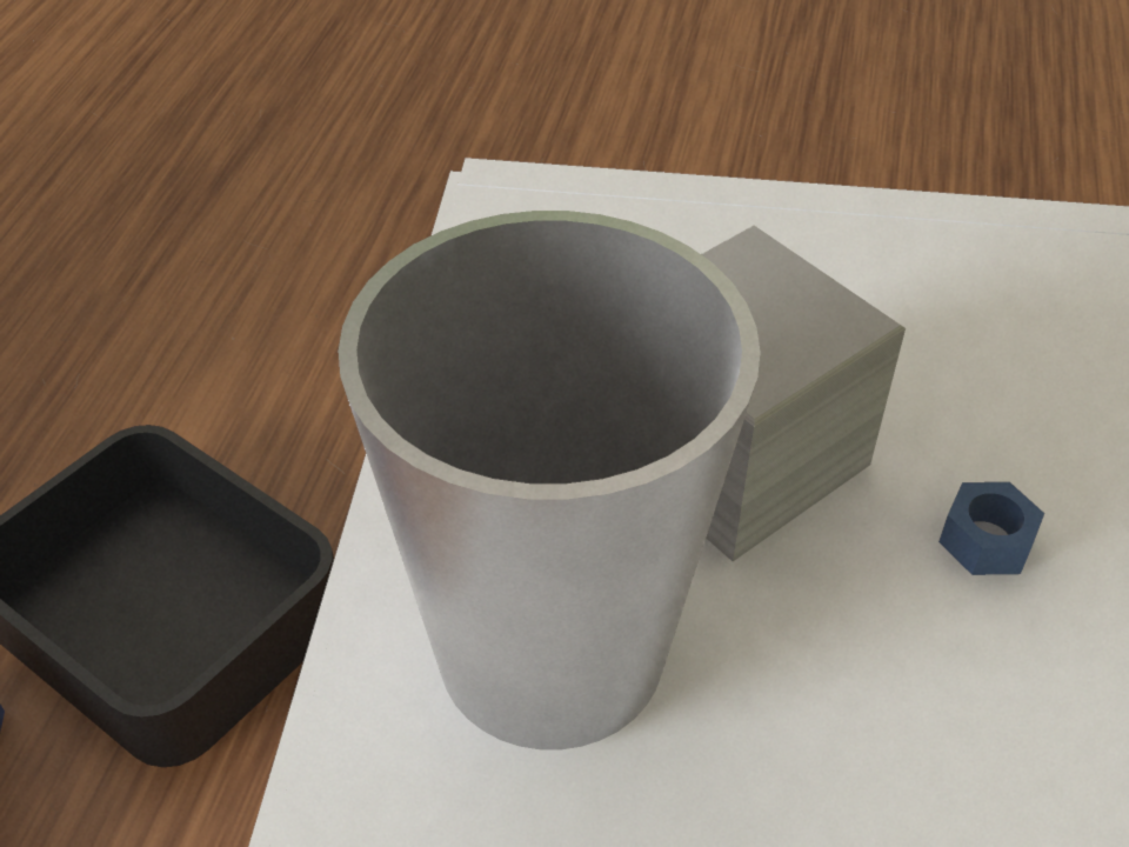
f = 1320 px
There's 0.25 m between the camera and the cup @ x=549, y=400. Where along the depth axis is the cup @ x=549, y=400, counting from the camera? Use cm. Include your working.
Distance from the camera = 25.0 cm (as stated)
There's nothing to calculate: the depth is 25.0 cm.
